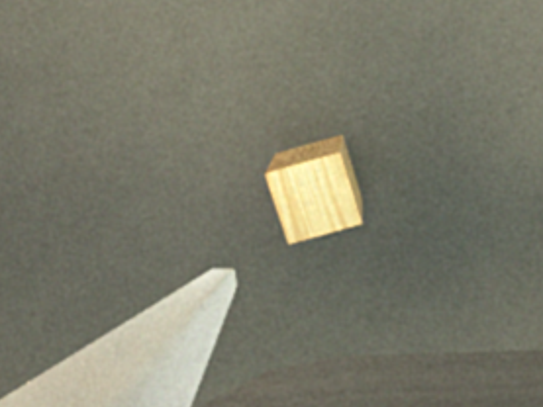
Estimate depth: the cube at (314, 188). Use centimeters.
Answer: 23.7 centimetres
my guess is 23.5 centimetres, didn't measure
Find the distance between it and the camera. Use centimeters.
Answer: 23.7 centimetres
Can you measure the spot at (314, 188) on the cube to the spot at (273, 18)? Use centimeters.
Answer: 6.9 centimetres
